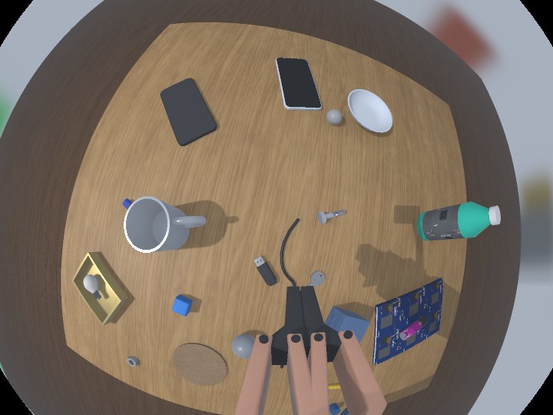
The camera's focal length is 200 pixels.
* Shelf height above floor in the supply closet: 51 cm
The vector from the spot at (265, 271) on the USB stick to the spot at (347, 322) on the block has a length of 14.6 cm.
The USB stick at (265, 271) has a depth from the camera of 28.2 cm.
